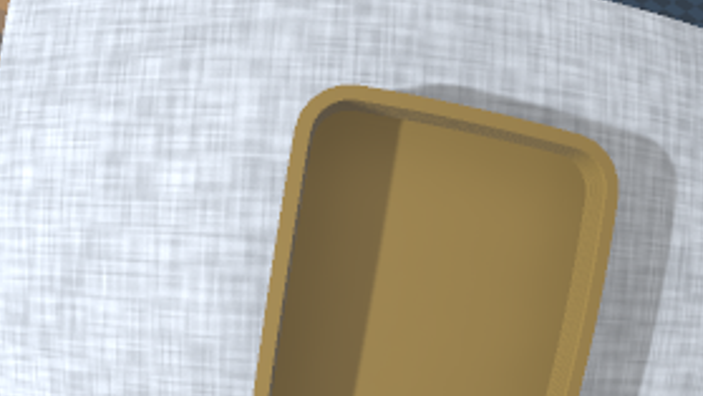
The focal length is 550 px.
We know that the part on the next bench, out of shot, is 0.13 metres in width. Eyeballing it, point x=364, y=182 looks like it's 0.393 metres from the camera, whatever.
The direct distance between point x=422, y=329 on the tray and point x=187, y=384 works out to 0.134 metres.
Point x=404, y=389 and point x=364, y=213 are 0.099 metres apart.
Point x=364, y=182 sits 0.29 metres from the camera.
